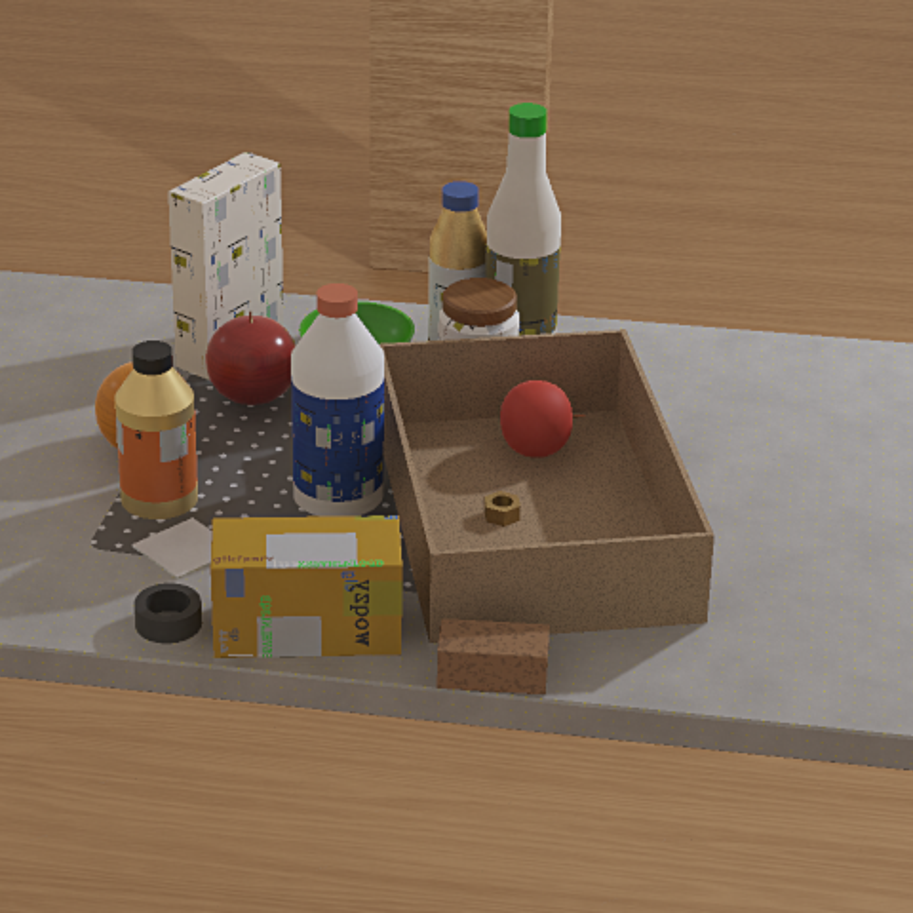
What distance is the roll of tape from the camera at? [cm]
Maybe 181 cm.
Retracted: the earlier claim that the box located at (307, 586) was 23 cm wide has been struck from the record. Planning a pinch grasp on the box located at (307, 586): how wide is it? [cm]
About 13 cm.
